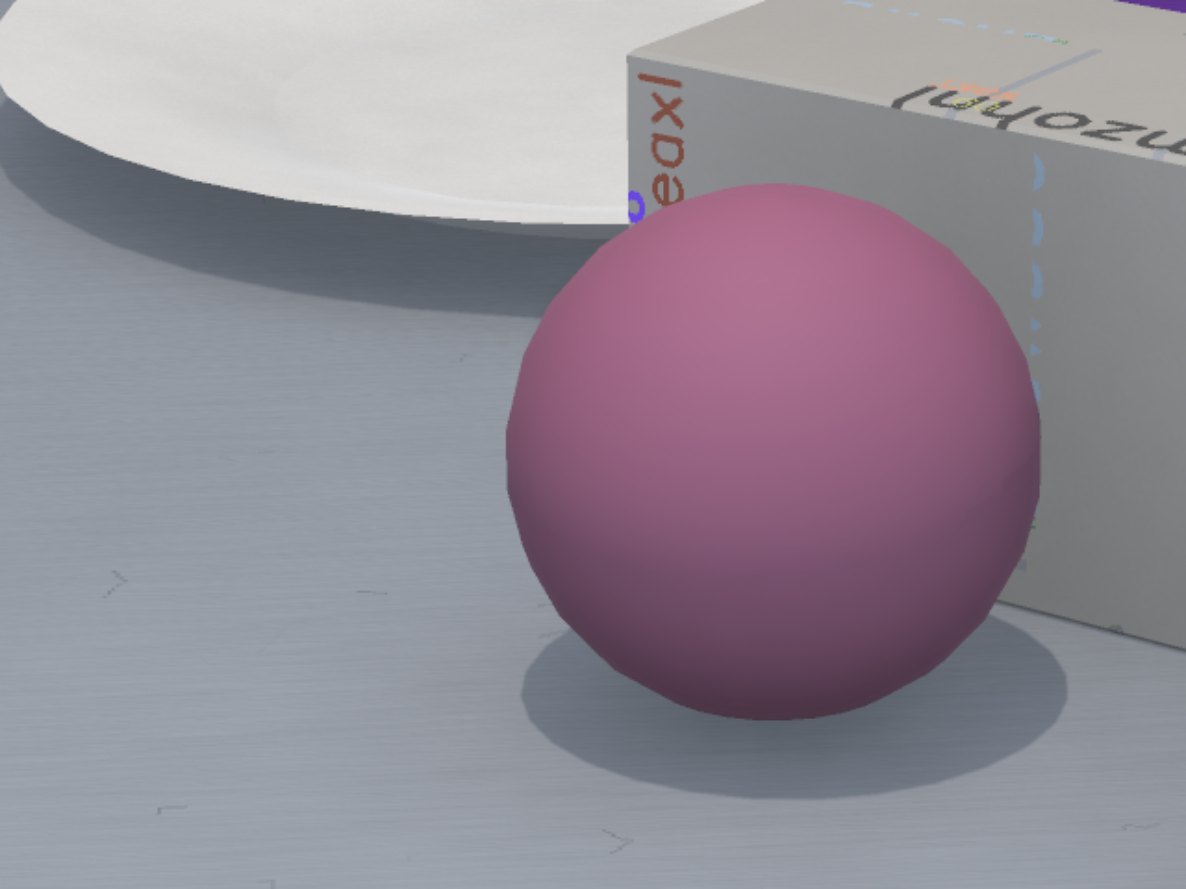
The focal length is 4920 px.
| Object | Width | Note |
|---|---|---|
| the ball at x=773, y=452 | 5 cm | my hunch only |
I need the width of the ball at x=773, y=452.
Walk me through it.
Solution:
Depth ≈ 60.1 cm
Edges: (506, 451), (1040, 451)
Apparent size = 1040 - 506 = 534 px
Real size = depth · apparent size / focal length = 60.1 · 534 / 4920 = 6.5 cm
